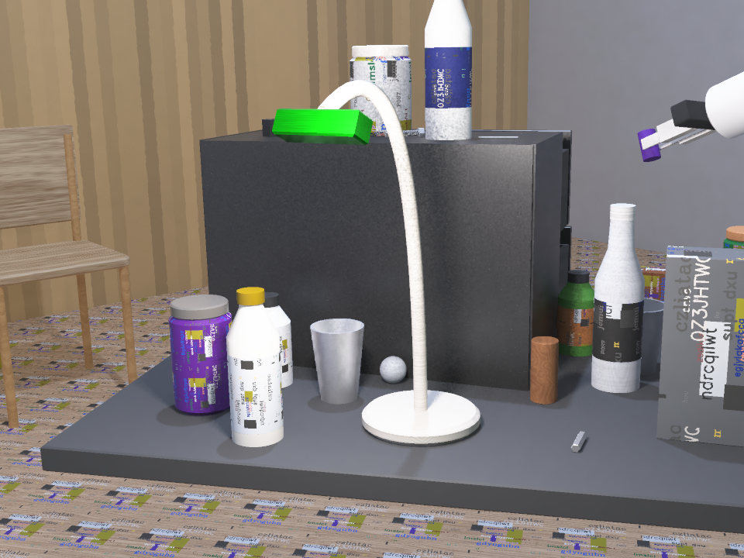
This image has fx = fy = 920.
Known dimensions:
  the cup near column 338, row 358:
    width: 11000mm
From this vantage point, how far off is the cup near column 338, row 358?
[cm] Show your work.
11000mm can't be right, so I'll go by the picture.
Real span ~ 5.5 cm
Edge pixels: (315, 361), (360, 361)
Span in the image = 360 - 315 = 45 px
Distance from the camera = focal length * real span / span in the image = 920 * 5.5 / 45 = 112.4 cm
